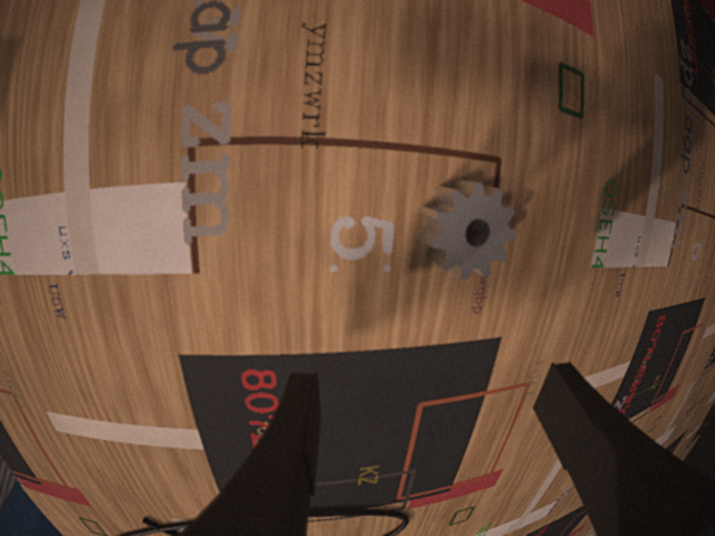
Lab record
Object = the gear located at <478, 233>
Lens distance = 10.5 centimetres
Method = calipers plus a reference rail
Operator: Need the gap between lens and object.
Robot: 10.5 centimetres
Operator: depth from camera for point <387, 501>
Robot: 15.4 centimetres
